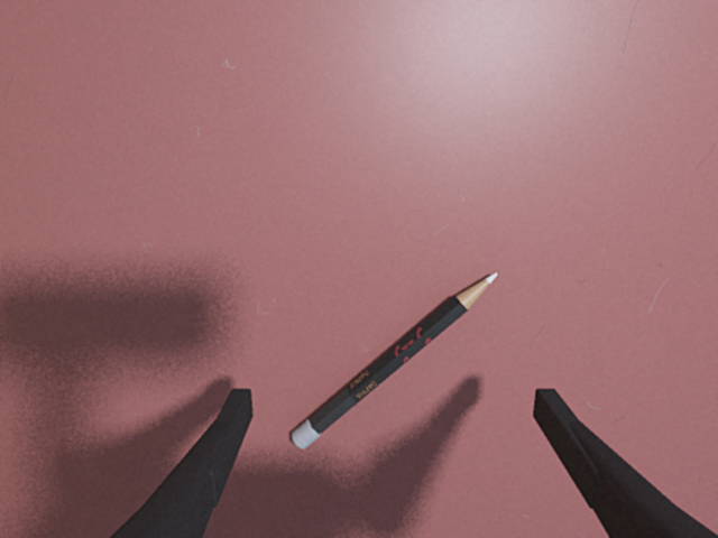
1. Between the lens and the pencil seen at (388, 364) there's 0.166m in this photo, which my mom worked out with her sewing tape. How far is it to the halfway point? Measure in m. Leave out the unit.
0.083
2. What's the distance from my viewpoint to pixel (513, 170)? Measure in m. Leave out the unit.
0.157
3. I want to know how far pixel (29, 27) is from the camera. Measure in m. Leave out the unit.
0.138
